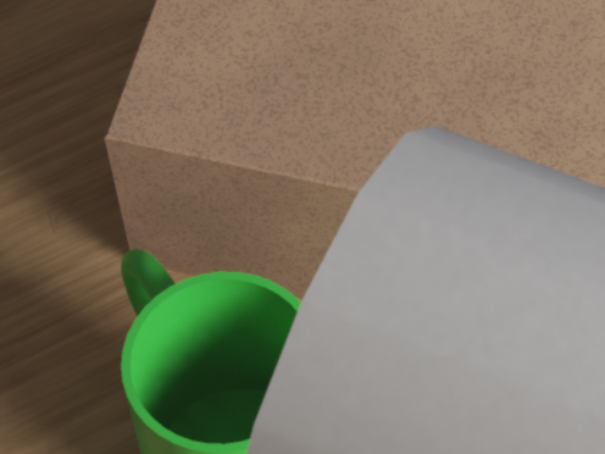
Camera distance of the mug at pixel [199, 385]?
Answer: 84.7 centimeters.
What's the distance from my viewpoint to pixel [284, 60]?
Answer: 82.6 centimeters.
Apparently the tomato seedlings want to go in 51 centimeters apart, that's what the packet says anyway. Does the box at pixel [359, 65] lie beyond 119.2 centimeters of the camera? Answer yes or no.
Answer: No.
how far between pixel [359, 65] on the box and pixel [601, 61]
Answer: 8.6 centimeters.
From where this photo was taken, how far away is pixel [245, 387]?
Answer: 85.7 centimeters.
